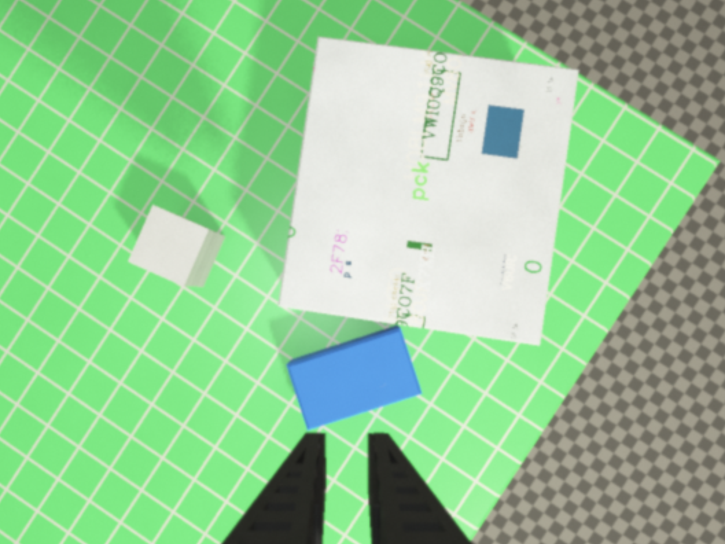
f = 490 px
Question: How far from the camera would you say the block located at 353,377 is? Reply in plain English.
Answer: The block located at 353,377 is at a depth of 0.194 metres.

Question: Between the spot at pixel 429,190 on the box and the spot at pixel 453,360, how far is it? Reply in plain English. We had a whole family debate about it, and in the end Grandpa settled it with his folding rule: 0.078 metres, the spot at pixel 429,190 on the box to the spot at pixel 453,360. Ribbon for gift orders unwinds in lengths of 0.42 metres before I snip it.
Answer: Going straight from the spot at pixel 429,190 on the box to the spot at pixel 453,360 covers 0.078 metres.

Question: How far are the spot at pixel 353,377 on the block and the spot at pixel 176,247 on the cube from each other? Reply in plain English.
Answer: The Euclidean distance from the spot at pixel 353,377 on the block to the spot at pixel 176,247 on the cube measures 0.085 metres.

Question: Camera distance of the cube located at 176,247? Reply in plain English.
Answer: The camera sees the cube located at 176,247 at a depth of 0.186 metres.

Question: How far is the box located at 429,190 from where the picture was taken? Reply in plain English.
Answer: The distance from the camera to the box located at 429,190 is 0.17 metres.

